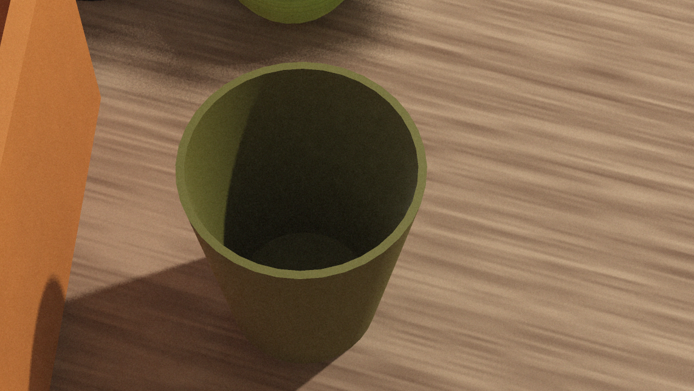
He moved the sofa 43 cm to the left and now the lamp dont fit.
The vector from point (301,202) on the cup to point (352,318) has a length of 6.6 cm.
